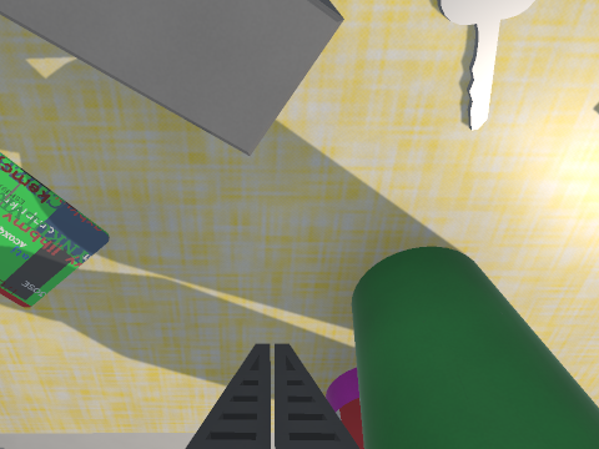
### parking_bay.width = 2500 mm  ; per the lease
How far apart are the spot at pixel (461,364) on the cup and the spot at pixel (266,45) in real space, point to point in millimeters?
94

